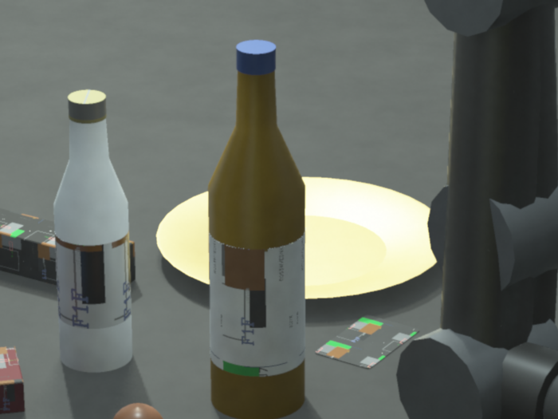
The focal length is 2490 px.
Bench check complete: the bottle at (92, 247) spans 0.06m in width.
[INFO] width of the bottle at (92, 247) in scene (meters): 0.06
